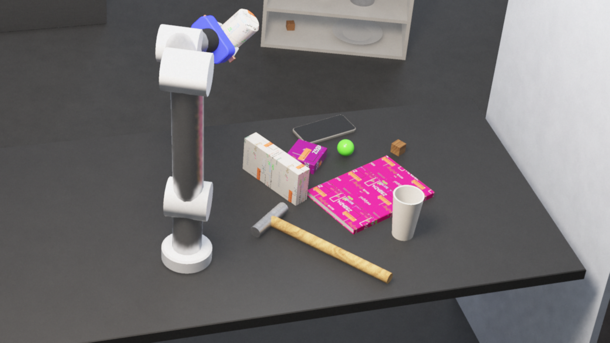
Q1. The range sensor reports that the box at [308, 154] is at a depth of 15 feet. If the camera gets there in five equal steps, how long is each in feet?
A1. 3 feet.

